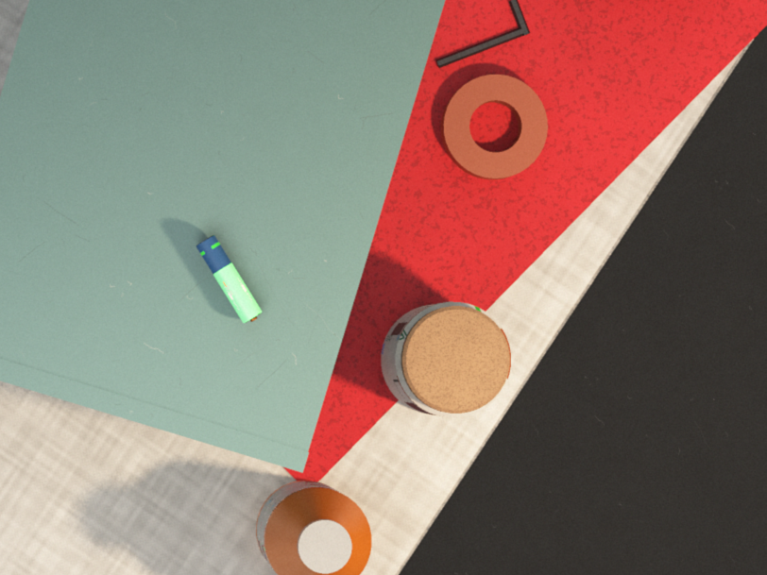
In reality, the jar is 0.07 metres wide.
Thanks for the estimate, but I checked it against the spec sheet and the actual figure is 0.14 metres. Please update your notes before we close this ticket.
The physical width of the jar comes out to 0.14 metres.
